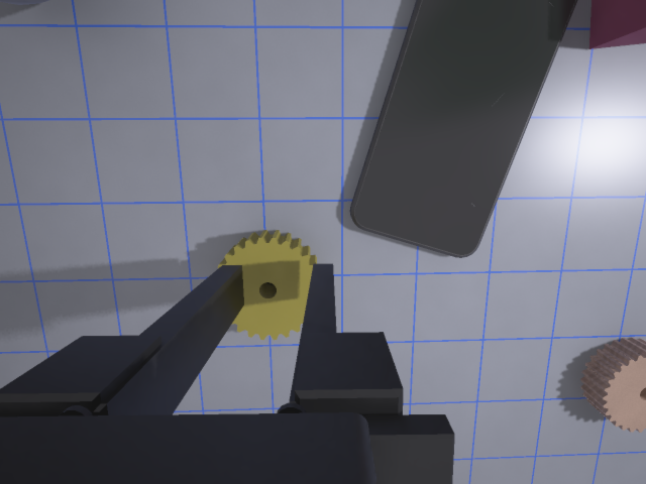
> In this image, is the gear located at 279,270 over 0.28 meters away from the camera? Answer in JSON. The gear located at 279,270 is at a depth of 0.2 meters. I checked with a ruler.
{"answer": false}
